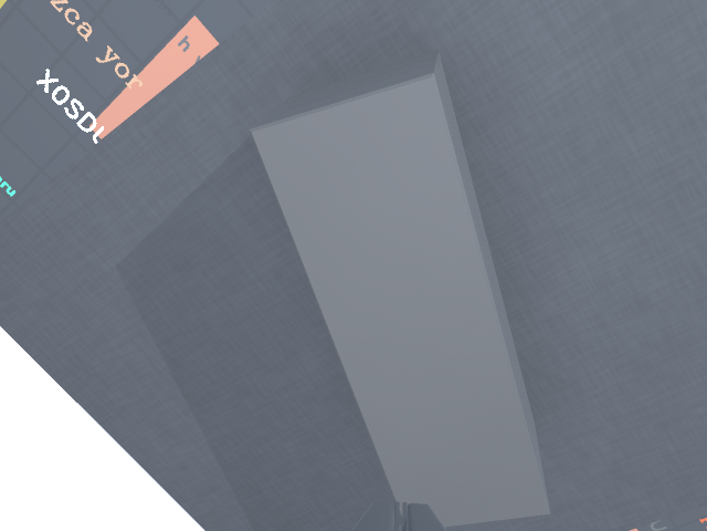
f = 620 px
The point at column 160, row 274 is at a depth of 0.291m.
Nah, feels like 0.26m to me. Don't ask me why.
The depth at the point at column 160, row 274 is 0.291m.
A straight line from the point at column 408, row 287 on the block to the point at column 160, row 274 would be 0.135m long.
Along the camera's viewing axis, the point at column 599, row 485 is 0.307m out.
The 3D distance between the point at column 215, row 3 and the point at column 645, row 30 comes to 0.157m.
